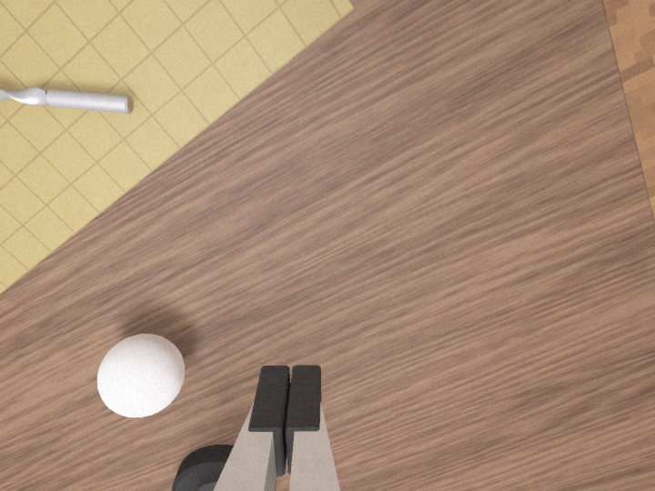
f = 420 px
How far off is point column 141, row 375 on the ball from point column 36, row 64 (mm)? About 198 millimetres
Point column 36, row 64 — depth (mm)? About 240 millimetres
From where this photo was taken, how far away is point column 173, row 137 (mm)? About 256 millimetres
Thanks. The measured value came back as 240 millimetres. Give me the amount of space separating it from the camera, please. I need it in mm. 240 millimetres
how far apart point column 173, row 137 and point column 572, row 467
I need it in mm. About 402 millimetres
